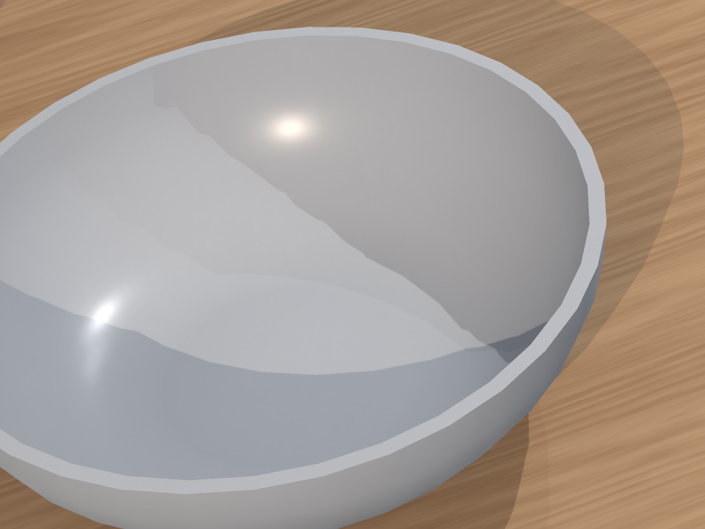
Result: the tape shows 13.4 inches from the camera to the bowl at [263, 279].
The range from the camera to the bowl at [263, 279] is 13.4 inches.
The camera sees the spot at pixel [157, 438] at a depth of 12.5 inches.
